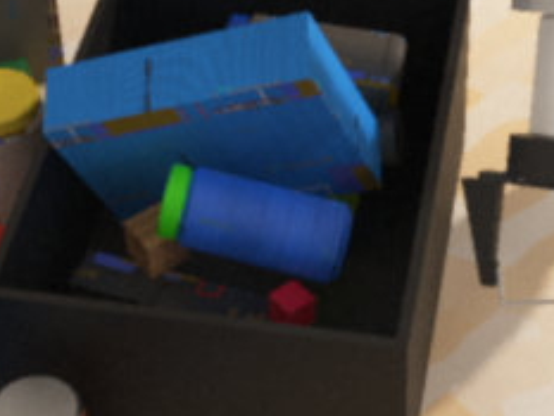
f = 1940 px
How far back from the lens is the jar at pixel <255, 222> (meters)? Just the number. 1.4
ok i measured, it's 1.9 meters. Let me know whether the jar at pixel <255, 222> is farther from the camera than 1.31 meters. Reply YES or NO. YES
